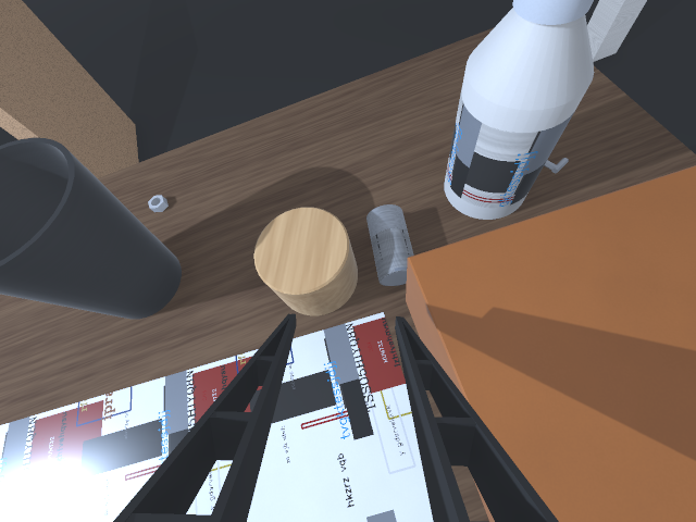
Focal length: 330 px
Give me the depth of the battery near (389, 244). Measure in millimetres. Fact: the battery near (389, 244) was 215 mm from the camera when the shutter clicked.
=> 215 mm.
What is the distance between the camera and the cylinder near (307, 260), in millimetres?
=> 195 mm.
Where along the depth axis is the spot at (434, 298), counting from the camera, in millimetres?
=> 152 mm.
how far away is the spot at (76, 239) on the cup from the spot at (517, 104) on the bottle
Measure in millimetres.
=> 221 mm.
